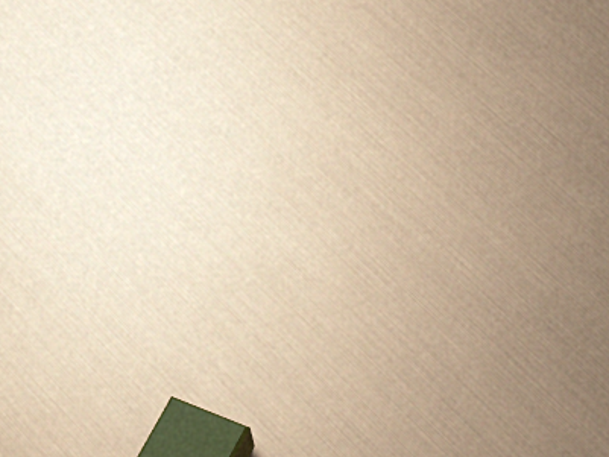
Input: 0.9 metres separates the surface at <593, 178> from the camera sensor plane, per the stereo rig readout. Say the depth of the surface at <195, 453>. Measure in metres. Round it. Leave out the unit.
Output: 0.84
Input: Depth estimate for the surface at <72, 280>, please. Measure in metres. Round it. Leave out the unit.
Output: 0.9
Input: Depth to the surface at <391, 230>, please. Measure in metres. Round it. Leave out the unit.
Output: 0.9
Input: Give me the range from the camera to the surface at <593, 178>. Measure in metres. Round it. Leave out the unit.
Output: 0.9
